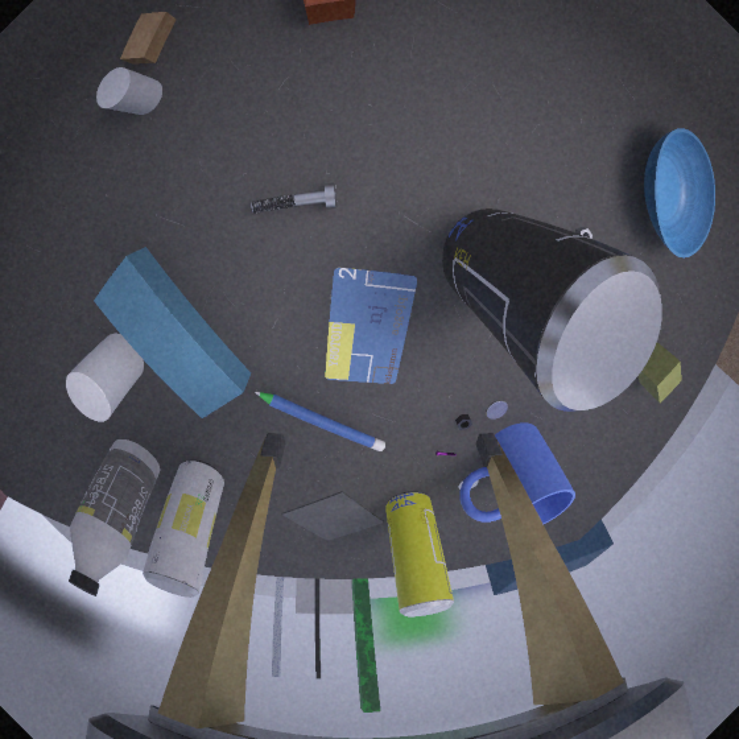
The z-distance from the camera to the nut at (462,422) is 272 millimetres.
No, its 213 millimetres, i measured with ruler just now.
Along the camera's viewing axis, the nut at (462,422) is 213 millimetres out.
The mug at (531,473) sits 183 millimetres from the camera.
